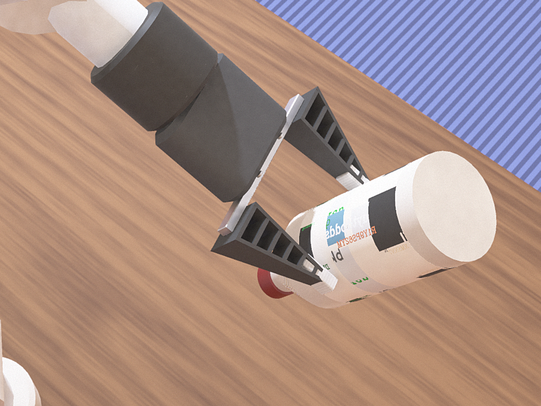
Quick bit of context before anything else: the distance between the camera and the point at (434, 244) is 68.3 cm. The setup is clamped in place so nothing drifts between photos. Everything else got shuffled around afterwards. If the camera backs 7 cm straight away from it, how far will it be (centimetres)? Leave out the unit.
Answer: 75.3
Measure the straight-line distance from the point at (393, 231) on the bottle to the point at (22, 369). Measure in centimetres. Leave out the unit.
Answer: 38
